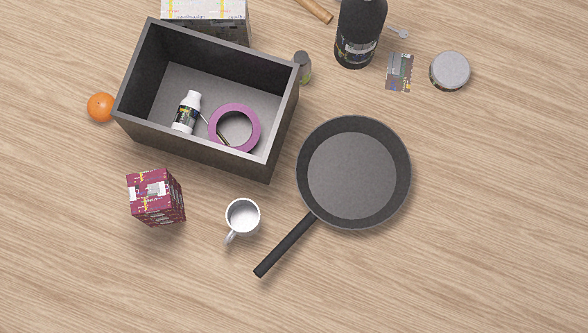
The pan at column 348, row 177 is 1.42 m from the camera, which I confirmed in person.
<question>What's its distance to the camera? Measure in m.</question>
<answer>1.42 m</answer>
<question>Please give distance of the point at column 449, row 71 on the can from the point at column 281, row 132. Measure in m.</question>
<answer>approximately 0.35 m</answer>
